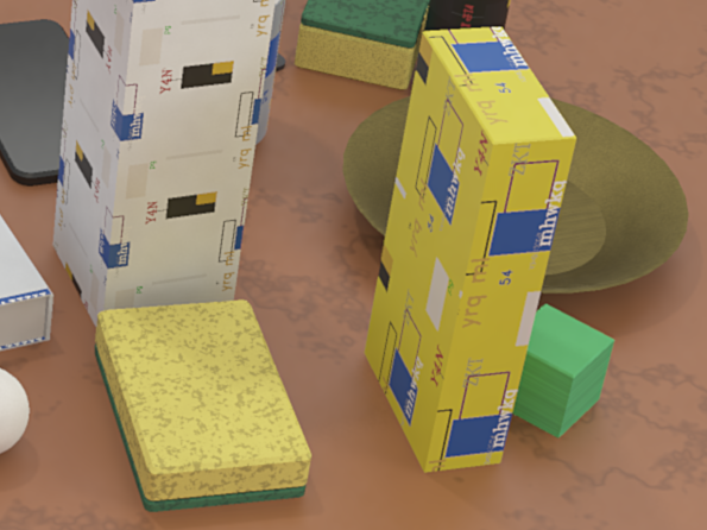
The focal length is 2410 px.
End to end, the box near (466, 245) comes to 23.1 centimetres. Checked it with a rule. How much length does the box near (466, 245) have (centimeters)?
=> 23.1 centimetres
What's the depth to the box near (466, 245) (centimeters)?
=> 118.5 centimetres
